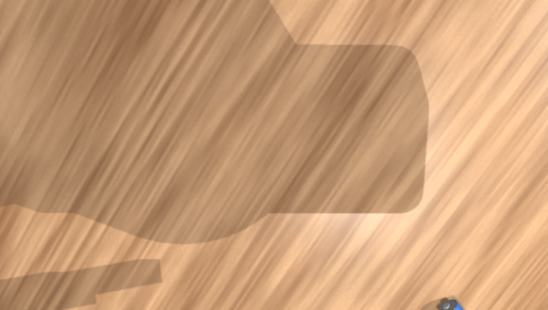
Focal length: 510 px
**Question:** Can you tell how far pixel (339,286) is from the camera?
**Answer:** ~243 millimeters

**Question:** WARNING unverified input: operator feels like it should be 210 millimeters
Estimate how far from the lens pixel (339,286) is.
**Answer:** ~243 millimeters

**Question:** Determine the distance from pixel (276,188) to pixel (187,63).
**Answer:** ~68 millimeters

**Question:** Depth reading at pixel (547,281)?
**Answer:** ~237 millimeters

